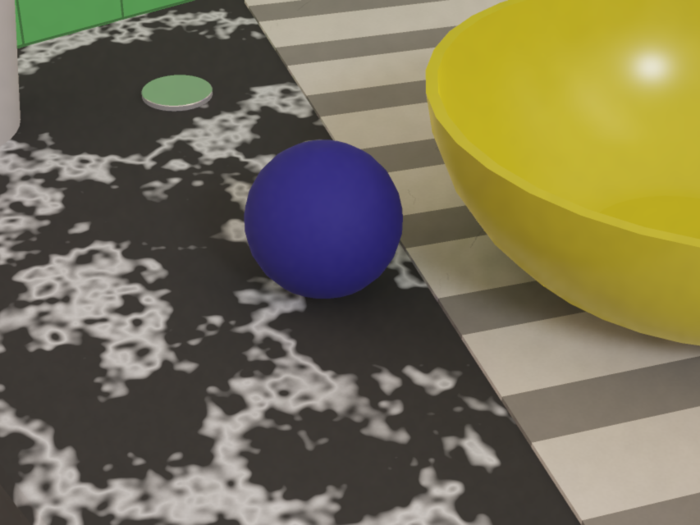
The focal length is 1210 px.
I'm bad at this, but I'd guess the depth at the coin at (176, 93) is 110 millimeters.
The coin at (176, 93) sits 401 millimeters from the camera.
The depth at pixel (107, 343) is 293 millimeters.
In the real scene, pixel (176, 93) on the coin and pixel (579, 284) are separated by 185 millimeters, point to point.
